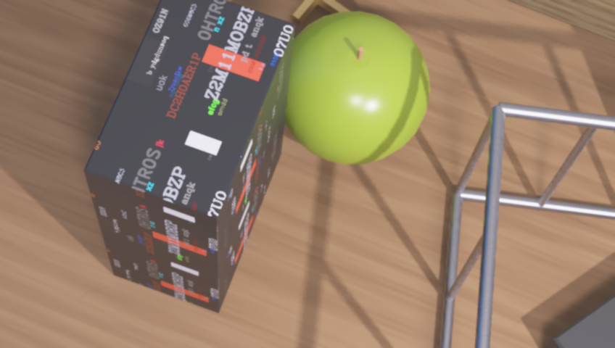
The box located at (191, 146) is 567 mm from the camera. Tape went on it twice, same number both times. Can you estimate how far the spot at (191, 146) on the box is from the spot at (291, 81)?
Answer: ~135 mm
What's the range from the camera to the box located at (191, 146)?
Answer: 567 mm
